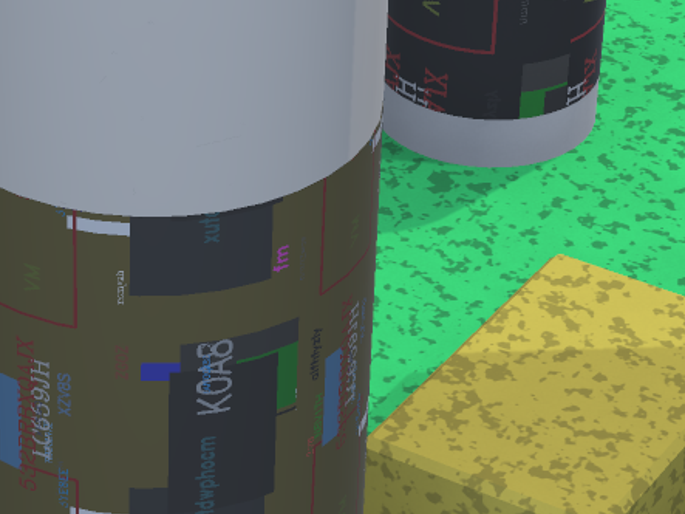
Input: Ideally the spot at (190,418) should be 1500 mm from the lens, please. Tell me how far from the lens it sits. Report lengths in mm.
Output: 630
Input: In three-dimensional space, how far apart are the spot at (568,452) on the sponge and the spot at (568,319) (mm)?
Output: 52
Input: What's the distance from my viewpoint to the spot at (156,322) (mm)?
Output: 617
